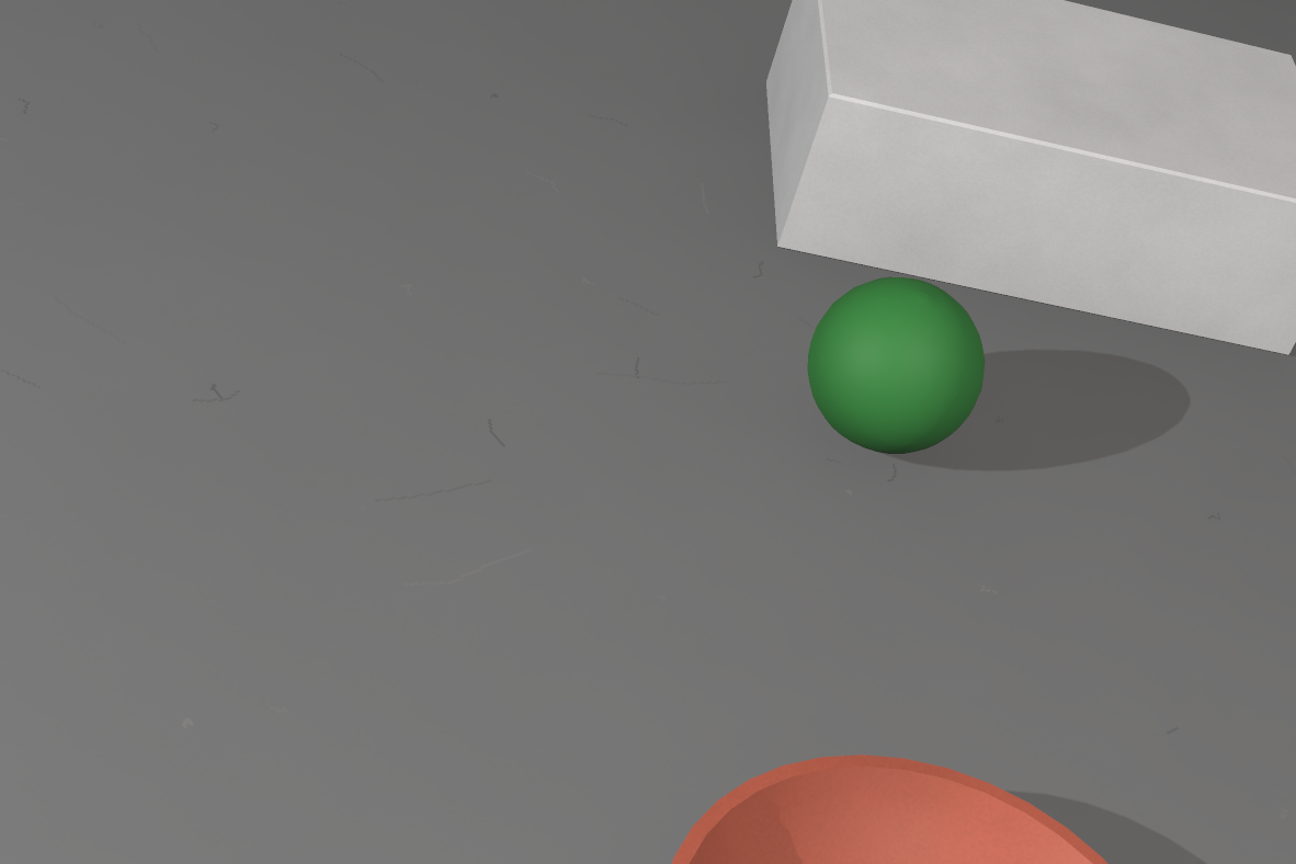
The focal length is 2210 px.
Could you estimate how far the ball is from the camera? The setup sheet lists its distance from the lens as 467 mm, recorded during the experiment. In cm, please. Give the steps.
Depth = 46.7 cm (given)
Answer: 46.7 cm
